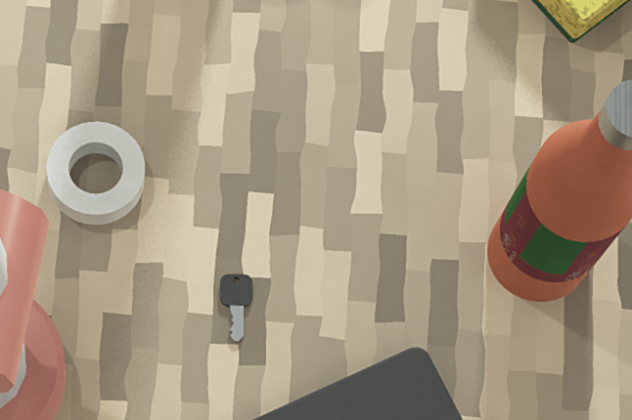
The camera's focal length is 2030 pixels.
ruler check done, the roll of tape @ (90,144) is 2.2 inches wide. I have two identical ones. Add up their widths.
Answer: That comes to 4.4 inches.
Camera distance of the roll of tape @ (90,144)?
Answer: 46.4 inches.
